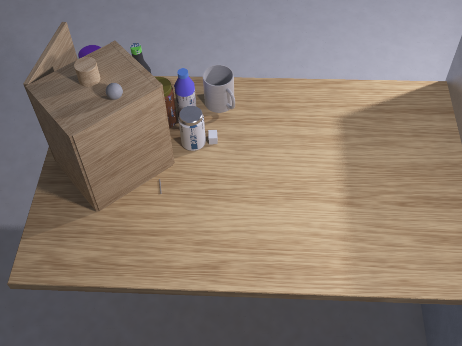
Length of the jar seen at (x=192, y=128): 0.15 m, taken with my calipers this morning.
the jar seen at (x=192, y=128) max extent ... 0.15 m.
